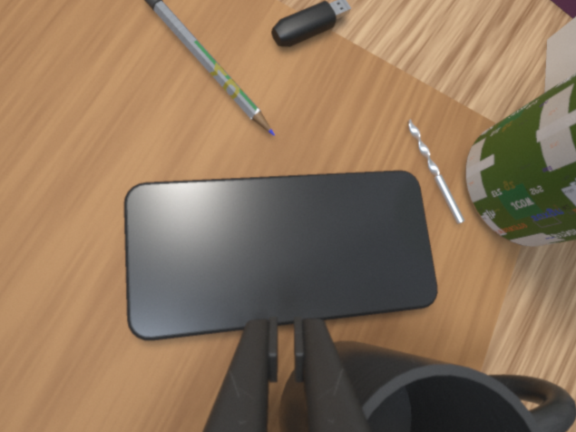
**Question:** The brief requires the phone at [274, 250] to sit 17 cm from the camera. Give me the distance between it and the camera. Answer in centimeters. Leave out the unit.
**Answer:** 20.1

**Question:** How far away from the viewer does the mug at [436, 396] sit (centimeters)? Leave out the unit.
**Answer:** 17.3

